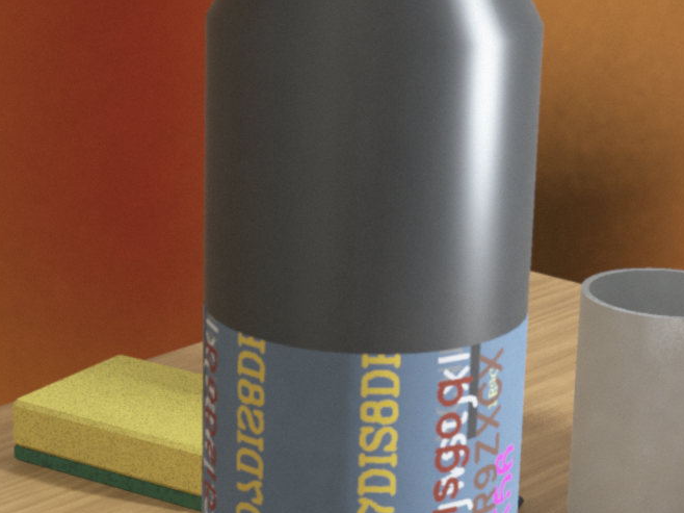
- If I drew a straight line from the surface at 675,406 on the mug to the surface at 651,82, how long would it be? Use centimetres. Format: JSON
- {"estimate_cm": 127.1}
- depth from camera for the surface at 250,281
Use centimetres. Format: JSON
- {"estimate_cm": 50}
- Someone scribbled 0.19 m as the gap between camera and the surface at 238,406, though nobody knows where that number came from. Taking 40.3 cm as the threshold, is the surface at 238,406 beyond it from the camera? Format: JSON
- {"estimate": true}
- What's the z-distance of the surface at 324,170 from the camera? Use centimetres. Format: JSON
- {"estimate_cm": 48.1}
